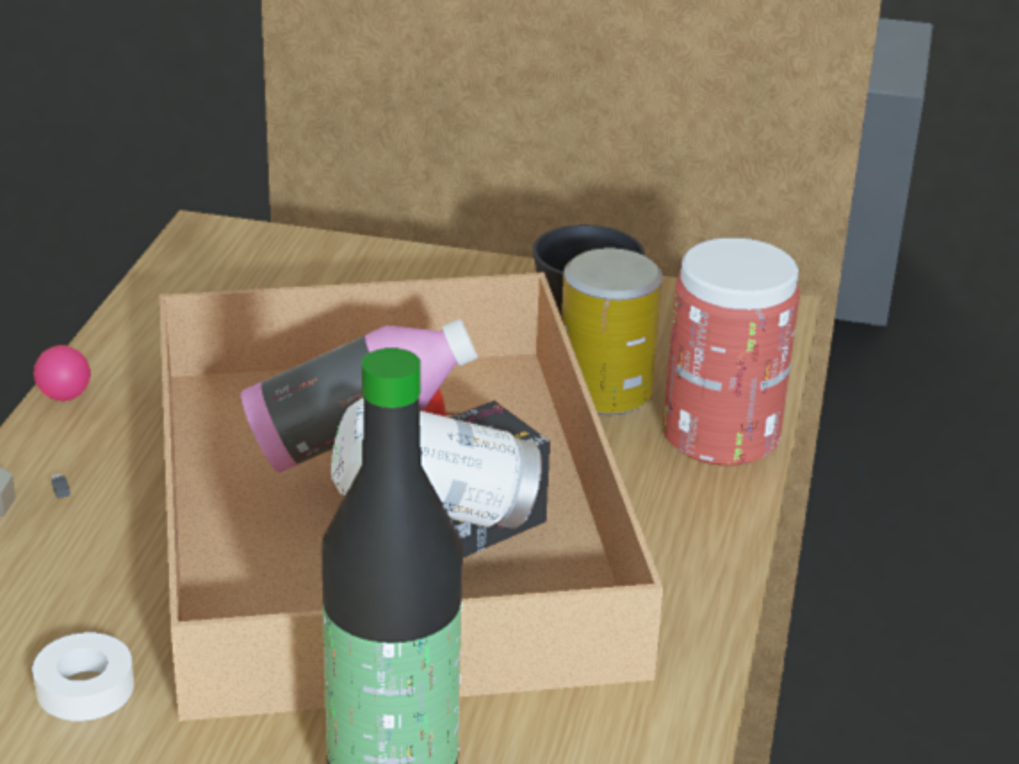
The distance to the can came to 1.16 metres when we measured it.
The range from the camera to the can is 1.16 metres.
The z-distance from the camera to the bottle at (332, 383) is 1.06 metres.
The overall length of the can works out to 0.1 metres.
